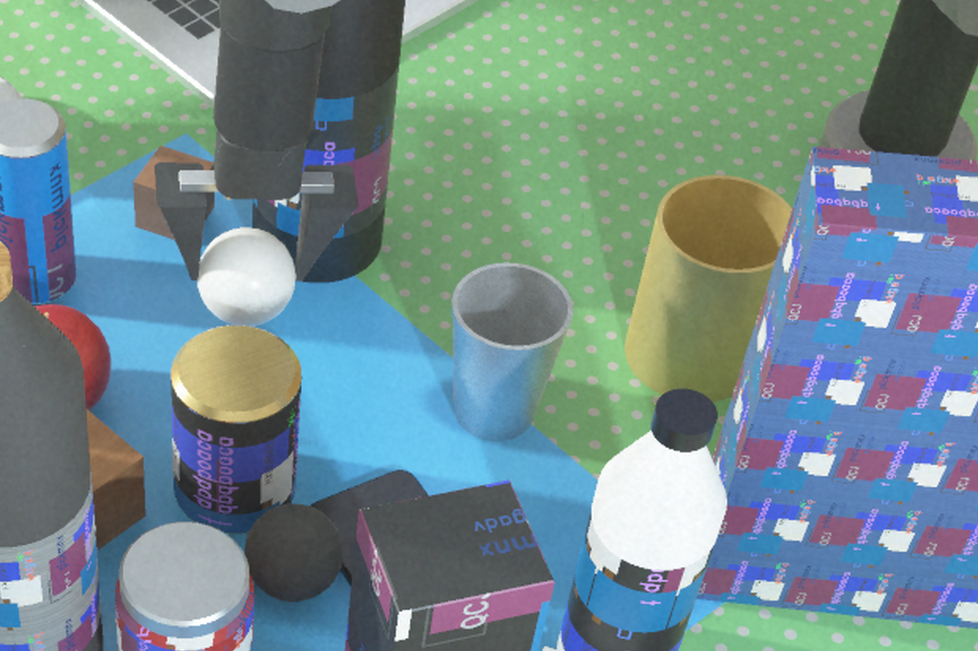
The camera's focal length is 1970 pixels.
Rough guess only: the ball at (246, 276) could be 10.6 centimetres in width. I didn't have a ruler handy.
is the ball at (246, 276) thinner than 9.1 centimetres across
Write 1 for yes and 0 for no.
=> 1
